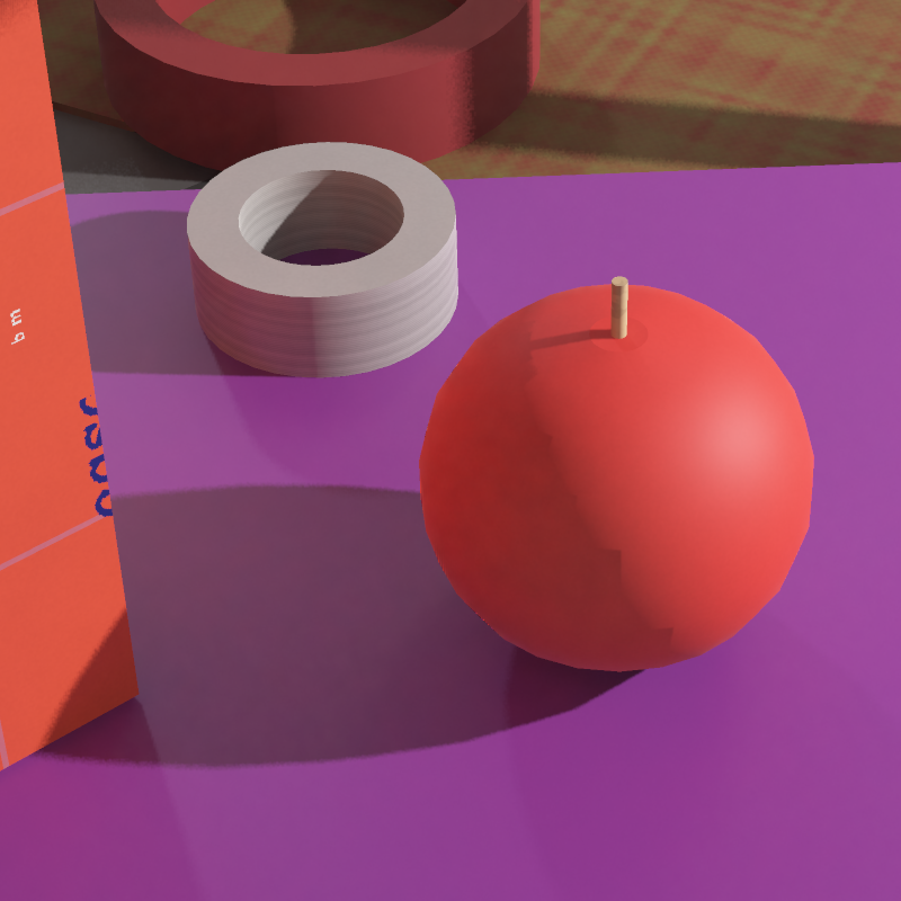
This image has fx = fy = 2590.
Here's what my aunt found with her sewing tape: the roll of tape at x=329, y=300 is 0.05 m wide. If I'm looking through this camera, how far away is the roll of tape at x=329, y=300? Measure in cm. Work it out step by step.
Actual size = 5.0 cm (your figure)
Opposite edges: (190, 265), (456, 254)
Apparent size = √((456 - 190)² + (265 - 254)²) = 266 px
Distance = focal length · actual size / apparent size = 2590 · 5.0 / 266 = 48.7 cm
